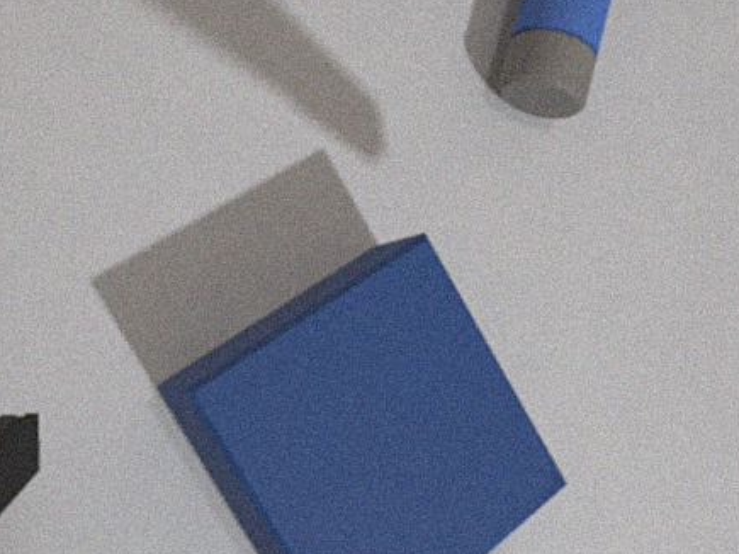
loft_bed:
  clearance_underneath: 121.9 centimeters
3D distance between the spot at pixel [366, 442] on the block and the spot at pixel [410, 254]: 3.3 centimeters
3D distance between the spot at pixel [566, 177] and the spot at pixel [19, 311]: 11.6 centimeters
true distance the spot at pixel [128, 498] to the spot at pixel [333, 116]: 8.1 centimeters
